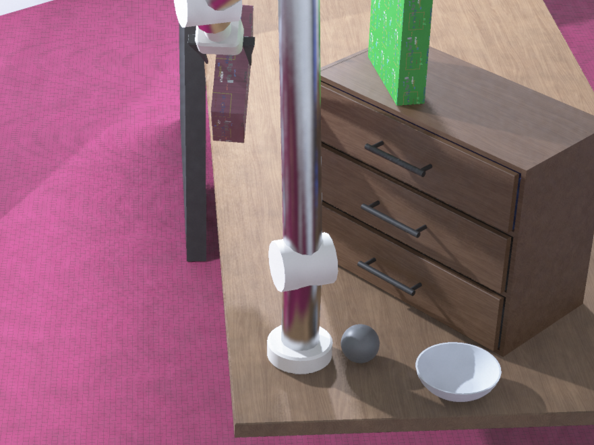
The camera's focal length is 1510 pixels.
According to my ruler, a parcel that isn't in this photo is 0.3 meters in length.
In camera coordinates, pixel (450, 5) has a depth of 3.9 meters.
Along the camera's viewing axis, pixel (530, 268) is 2.57 meters out.
